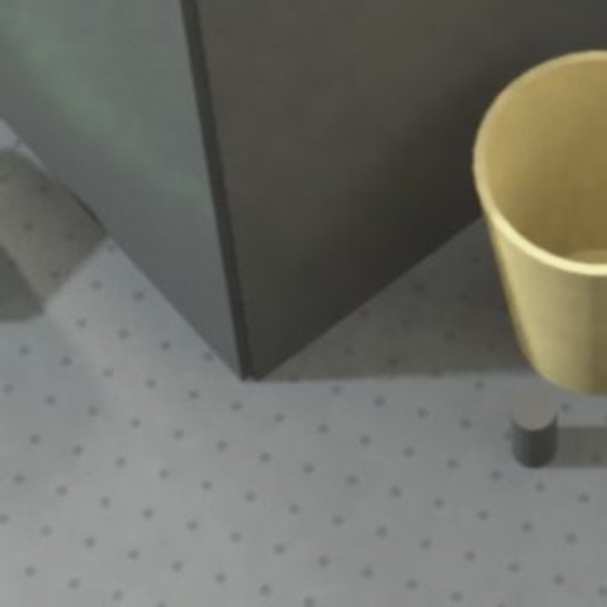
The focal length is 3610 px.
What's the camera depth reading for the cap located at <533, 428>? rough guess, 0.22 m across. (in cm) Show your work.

Actual size ≈ 1.4 cm
Edge pixels: (512, 428), (556, 428)
Apparent size = 556 − 512 = 44 px
Distance from the camera = focal length × actual size / apparent size = 3610 × 1.4 / 44 = 114.9 cm
